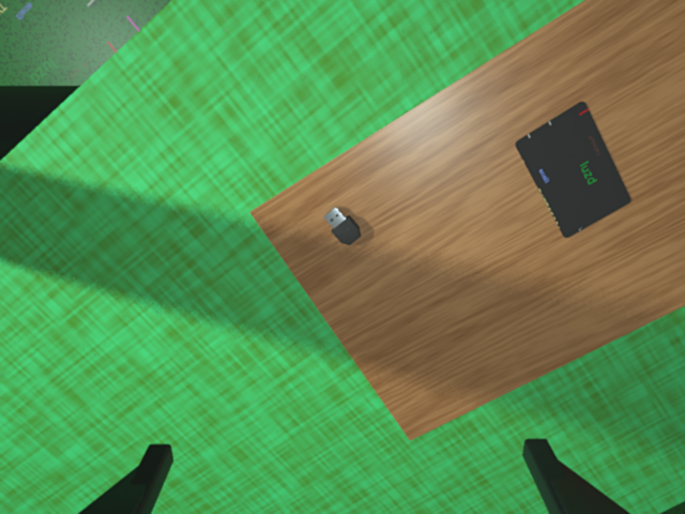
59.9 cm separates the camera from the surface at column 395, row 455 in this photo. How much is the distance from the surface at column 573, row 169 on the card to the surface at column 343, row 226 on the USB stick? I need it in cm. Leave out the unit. 23
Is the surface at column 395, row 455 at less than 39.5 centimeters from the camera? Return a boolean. false
